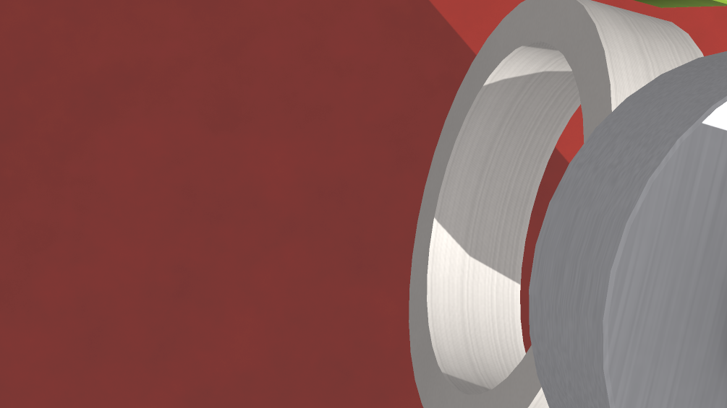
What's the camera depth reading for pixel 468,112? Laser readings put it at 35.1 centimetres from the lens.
35.1 centimetres.
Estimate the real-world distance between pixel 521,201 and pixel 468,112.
2.8 centimetres.
